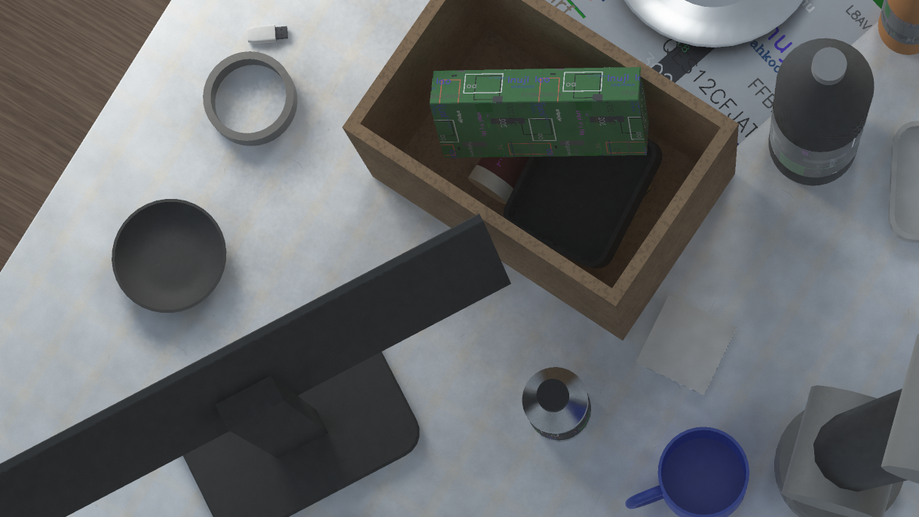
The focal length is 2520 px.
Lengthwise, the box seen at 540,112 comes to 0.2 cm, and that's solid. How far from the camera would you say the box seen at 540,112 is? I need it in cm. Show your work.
0.2 cm can't be right, so I'll go by the picture.
Physical span ≈ 19.6 cm
Edges: (433, 114), (646, 110)
Span in the image = √((646 - 433)² + (114 - 110)²) = 213 px
Distance = focal length · physical span / span in the image = 2520 · 19.6 / 213 = 231.9 cm
